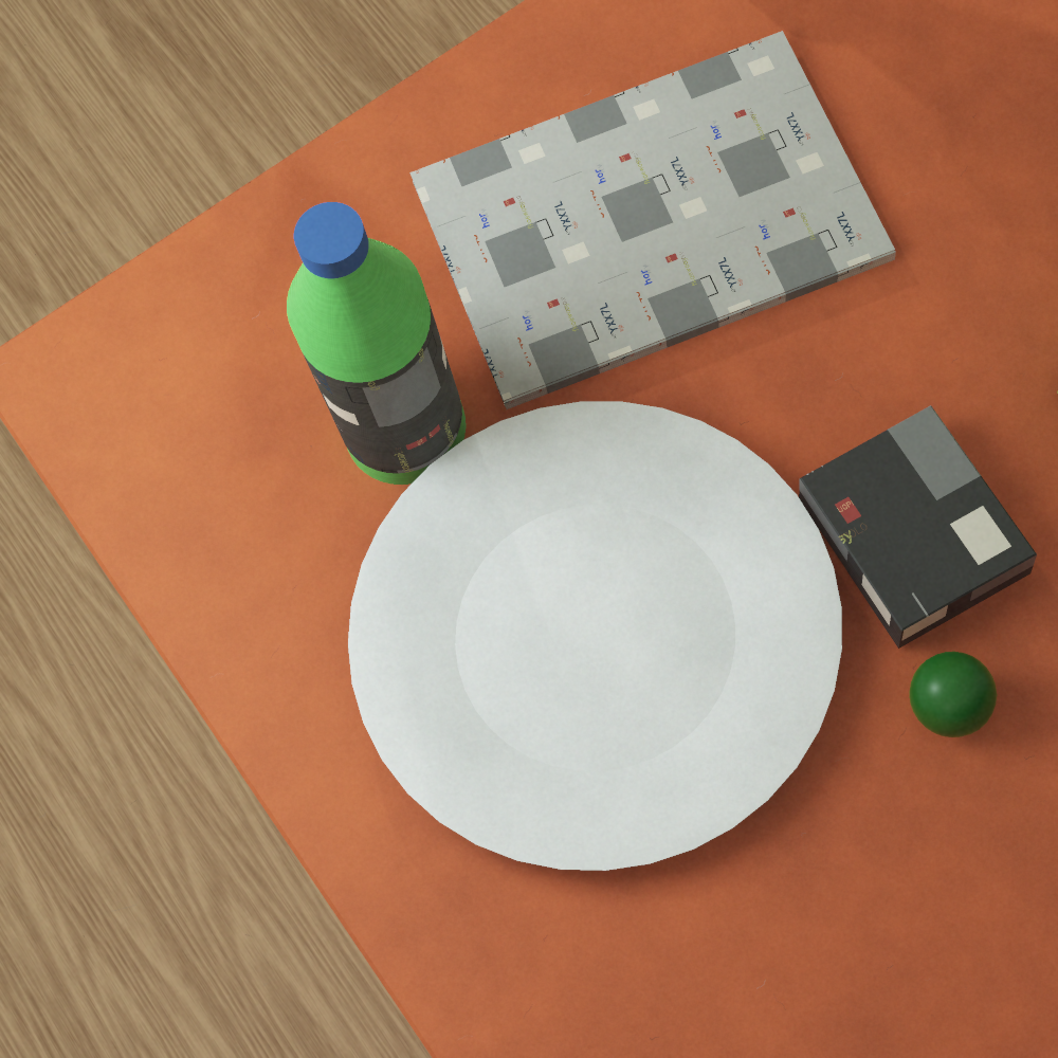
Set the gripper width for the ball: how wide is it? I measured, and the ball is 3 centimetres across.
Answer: 3 centimetres
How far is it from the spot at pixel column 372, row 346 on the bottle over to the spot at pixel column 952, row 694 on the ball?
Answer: 23.5 centimetres
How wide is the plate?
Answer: 18.2 centimetres
